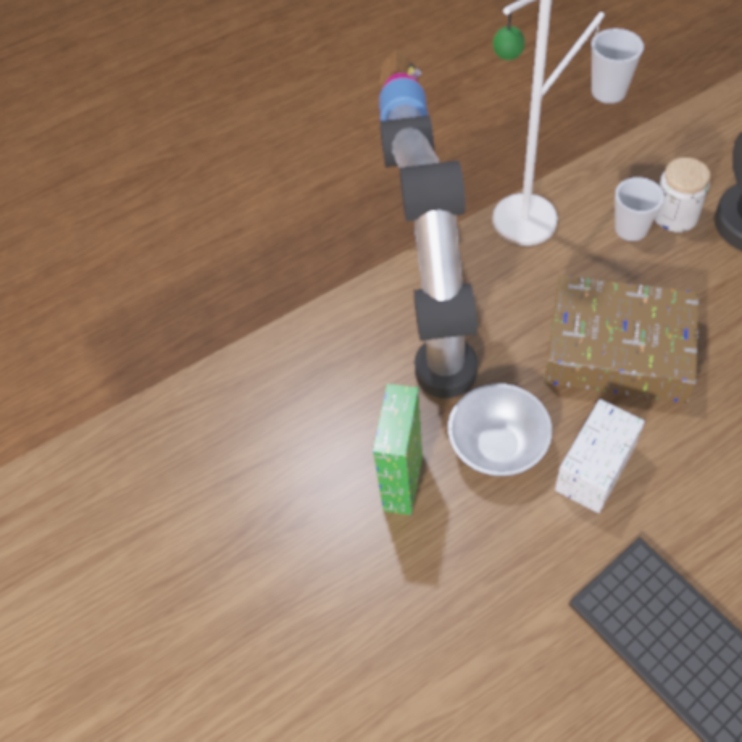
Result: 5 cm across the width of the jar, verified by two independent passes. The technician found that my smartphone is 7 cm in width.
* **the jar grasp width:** 5 cm
